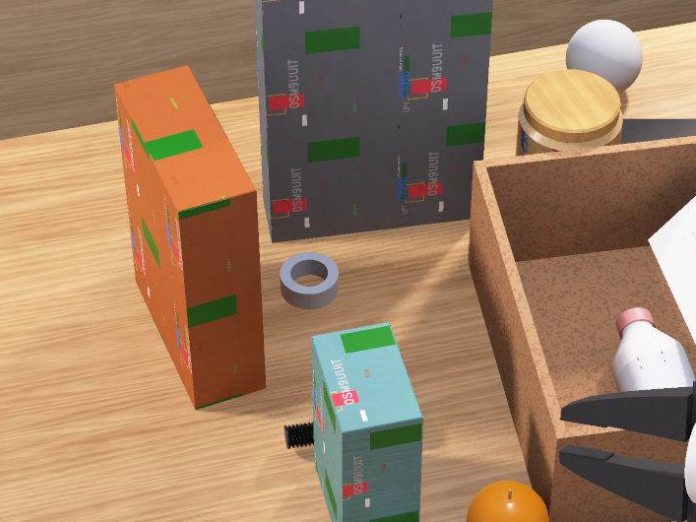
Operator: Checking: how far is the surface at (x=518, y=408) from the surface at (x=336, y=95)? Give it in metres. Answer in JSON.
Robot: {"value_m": 0.3}
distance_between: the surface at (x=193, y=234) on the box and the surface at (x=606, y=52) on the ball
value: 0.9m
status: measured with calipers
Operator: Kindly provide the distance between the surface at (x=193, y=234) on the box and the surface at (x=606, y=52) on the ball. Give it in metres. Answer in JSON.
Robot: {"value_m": 0.9}
